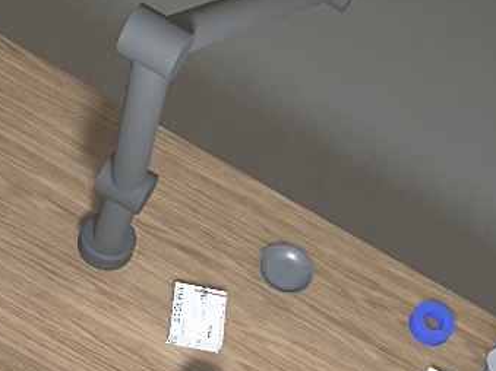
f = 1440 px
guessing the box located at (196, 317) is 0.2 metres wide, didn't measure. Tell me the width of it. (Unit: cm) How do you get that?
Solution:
Distance from the camera: about 197.0 cm
Opposite edges: (169, 312), (223, 321)
Apparent size = sqrt((223 - 169)^2 + (321 - 312)^2) = 55 px
True size = distance from the camera * apparent size / focal length = 197.0 * 55 / 1440 = 7.5 cm
